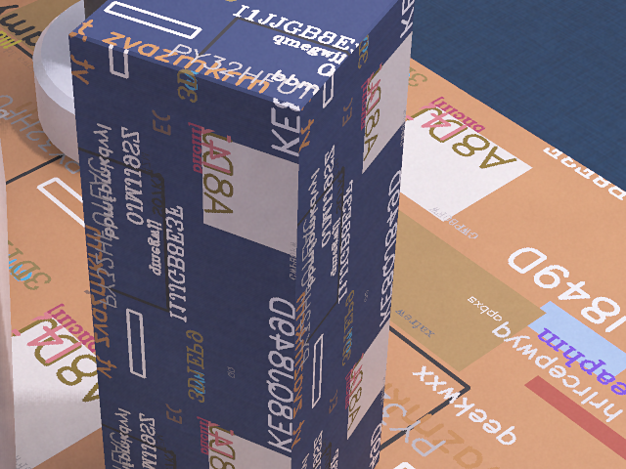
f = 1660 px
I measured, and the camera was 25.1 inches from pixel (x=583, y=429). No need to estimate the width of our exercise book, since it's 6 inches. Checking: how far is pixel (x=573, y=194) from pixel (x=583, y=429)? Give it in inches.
approx. 5.6 inches
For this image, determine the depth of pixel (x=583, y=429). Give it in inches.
25.1 inches
